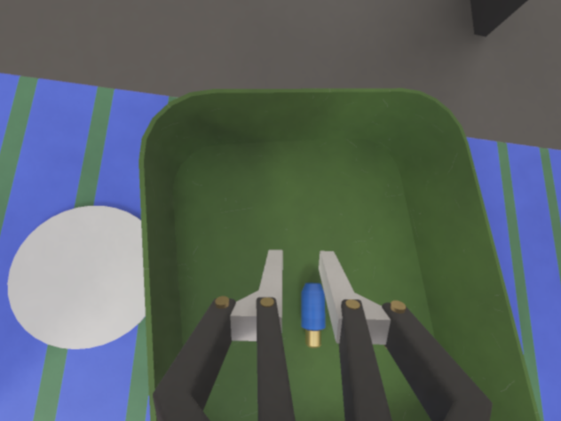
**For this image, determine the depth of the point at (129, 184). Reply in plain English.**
About 20.7 centimetres from the camera.

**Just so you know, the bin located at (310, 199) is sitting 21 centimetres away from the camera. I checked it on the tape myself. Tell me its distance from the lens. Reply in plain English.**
21 centimetres.

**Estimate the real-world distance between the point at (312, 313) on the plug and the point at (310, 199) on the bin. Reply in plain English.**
It comes to 8.5 centimetres.

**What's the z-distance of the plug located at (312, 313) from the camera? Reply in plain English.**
17.8 centimetres.

